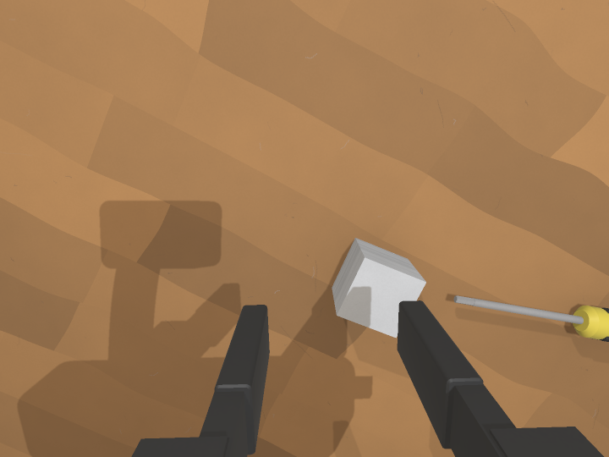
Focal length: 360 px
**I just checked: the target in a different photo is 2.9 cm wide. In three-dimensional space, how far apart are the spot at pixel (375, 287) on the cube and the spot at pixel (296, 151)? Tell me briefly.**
About 8 cm apart.

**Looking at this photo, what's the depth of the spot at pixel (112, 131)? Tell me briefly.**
18.8 cm or so.

